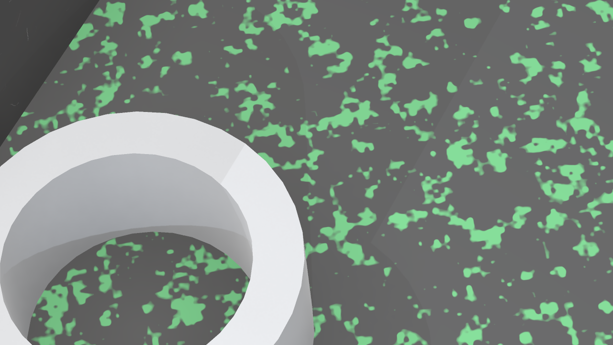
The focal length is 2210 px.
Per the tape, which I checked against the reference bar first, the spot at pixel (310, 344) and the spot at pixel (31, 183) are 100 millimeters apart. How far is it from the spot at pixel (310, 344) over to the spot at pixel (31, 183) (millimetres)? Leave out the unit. 100
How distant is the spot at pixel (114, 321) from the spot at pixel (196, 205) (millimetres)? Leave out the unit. 46
